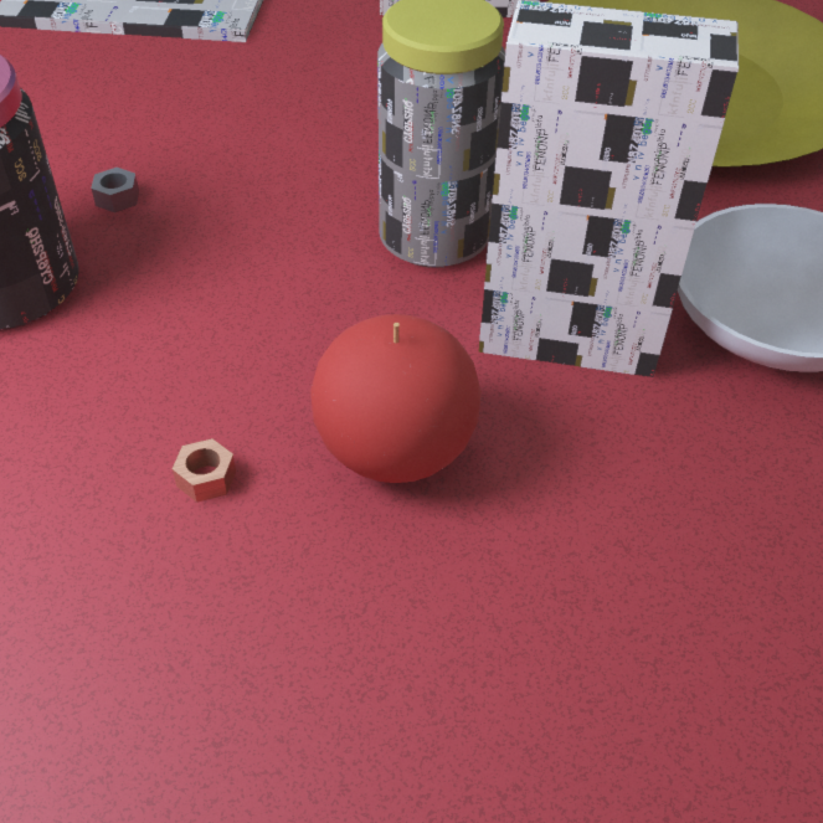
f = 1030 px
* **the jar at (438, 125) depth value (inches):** 21
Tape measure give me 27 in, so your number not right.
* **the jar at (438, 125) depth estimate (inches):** 27
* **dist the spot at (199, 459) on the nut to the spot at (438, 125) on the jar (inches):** 11
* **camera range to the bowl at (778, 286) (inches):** 30
